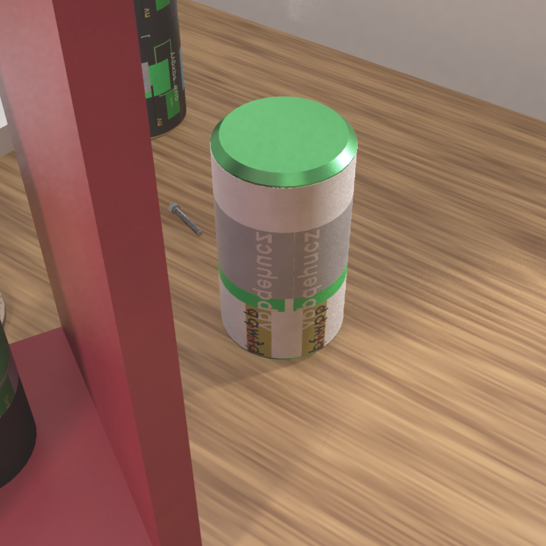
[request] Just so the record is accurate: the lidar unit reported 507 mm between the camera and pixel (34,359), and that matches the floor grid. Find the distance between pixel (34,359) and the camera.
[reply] 507 mm
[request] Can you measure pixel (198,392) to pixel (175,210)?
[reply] approximately 166 mm
